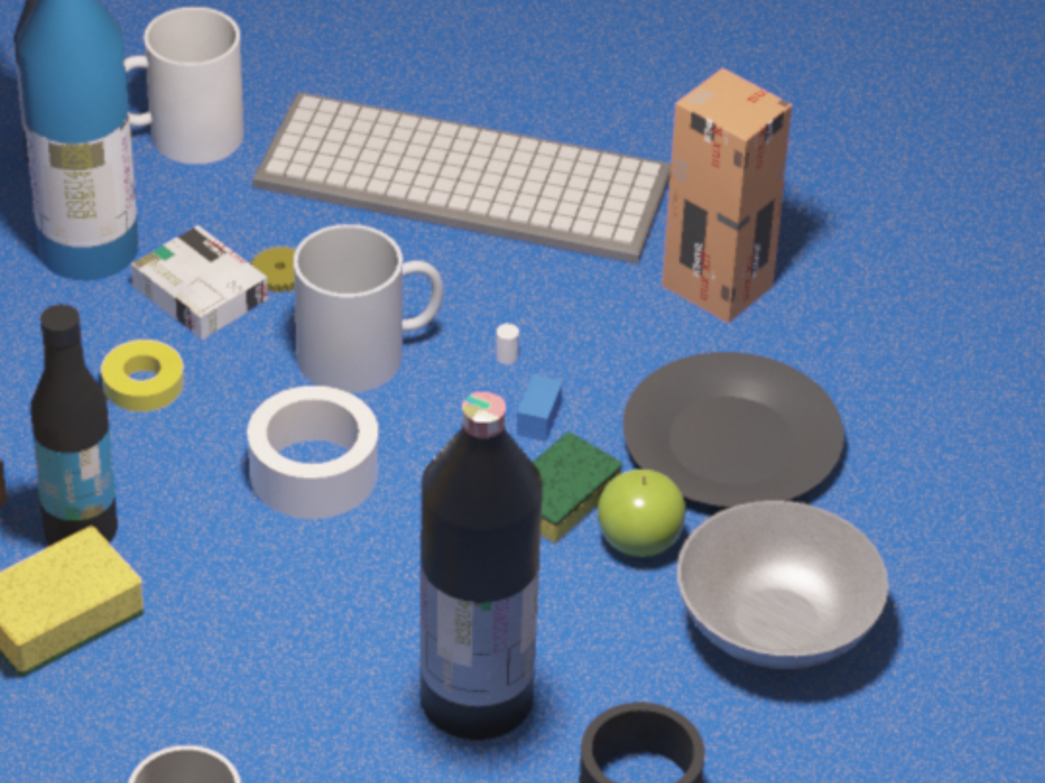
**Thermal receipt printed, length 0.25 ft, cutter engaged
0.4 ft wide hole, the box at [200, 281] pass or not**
yes

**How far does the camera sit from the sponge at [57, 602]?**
roughly 8.1 ft

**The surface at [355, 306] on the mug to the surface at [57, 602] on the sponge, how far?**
roughly 1.2 ft

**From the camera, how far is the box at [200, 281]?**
roughly 9.1 ft

